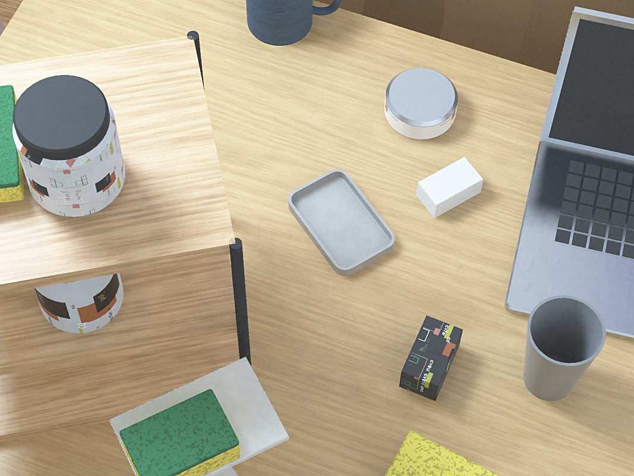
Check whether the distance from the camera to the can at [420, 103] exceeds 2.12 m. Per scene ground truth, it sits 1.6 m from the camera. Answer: no
